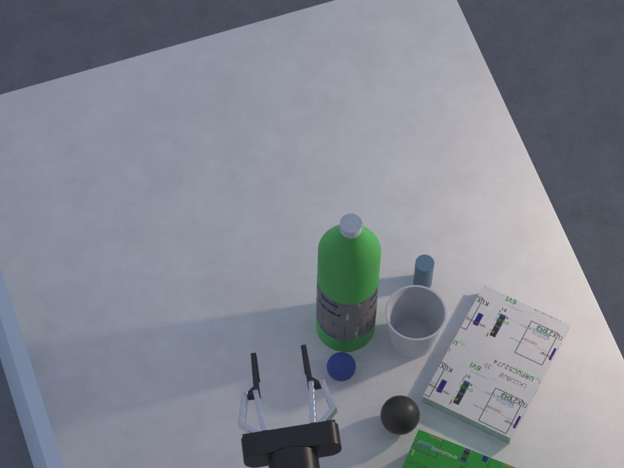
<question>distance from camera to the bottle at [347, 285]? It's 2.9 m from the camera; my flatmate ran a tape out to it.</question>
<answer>2.9 m</answer>
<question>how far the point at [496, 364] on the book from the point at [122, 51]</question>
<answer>about 1.52 m</answer>
